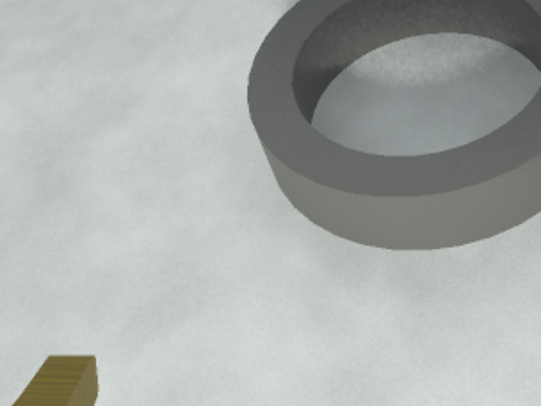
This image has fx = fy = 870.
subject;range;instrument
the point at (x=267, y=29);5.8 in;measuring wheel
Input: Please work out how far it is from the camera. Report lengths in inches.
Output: 5.8 in
